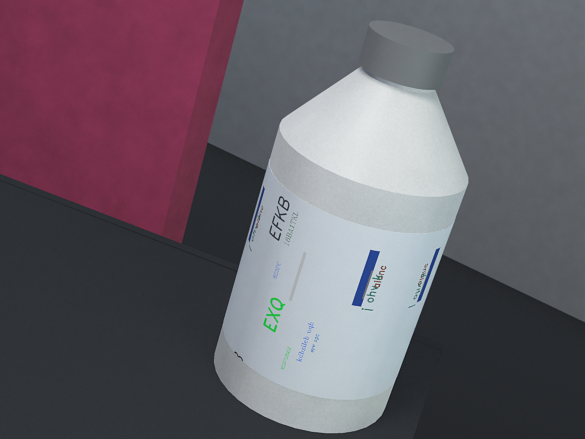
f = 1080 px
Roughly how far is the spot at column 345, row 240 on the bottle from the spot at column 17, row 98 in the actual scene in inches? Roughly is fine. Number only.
58
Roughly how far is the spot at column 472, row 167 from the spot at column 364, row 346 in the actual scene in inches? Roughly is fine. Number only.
131
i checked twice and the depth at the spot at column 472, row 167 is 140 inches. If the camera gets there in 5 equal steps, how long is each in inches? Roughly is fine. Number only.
28
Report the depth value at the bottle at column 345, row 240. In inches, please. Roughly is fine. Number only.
14
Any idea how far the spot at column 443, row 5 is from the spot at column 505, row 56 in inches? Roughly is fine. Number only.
10
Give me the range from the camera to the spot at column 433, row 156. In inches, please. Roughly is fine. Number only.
14
